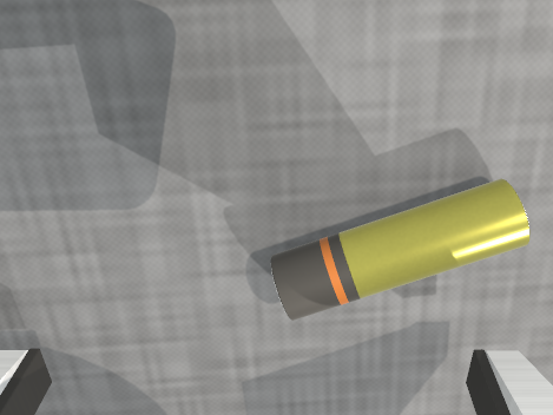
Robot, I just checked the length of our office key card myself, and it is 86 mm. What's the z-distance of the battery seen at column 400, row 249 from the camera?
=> 95 mm
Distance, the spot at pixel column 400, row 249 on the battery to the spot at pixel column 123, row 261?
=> 59 mm
